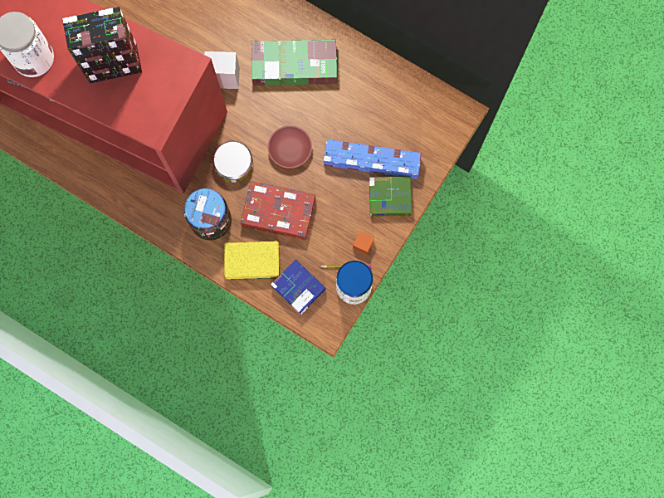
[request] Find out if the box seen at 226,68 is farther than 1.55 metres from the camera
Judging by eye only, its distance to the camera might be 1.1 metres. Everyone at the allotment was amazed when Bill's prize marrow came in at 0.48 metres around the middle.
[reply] yes
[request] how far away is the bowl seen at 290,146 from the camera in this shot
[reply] 2.36 metres
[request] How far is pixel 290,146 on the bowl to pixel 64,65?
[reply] 0.52 metres
